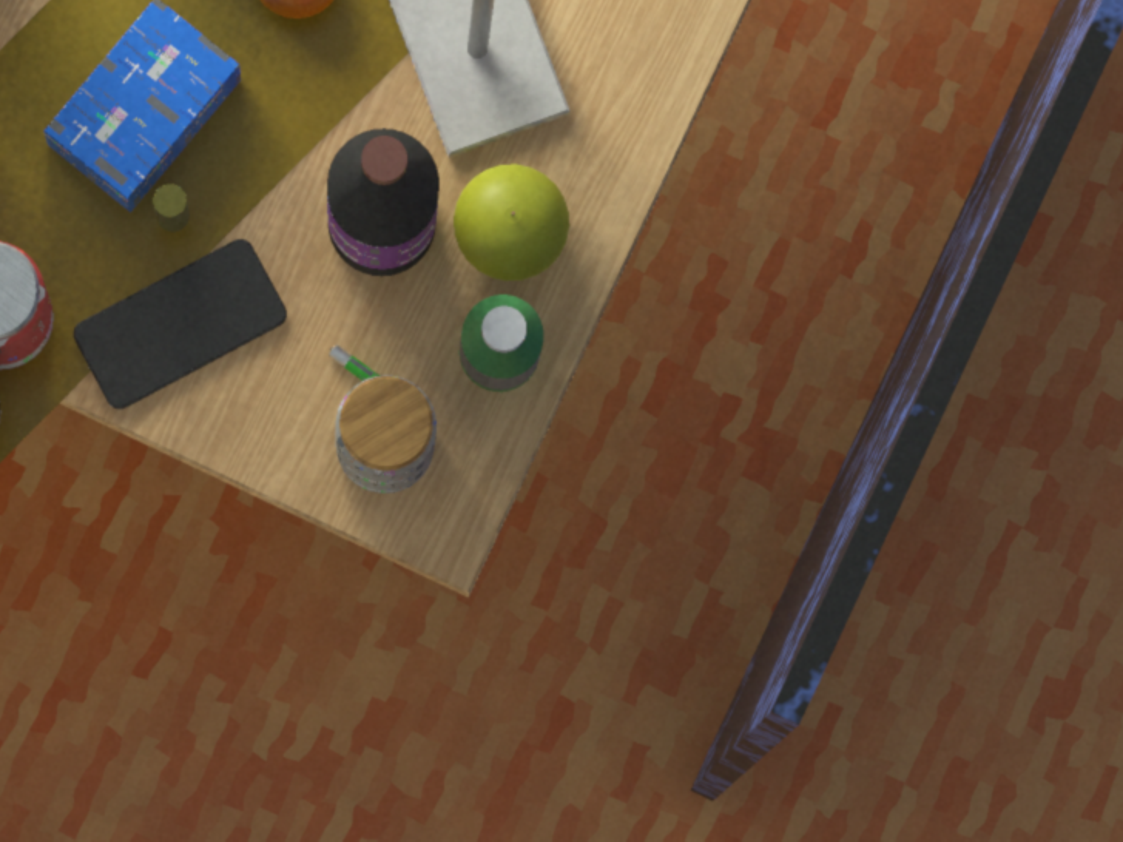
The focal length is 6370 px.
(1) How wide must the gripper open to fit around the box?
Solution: About 0.08 m.
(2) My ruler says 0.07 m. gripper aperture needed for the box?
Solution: 0.07 m, going by the figure you gave.
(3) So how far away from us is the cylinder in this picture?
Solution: Depth: 3.77 m.
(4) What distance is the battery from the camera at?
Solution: That's 3.81 m.
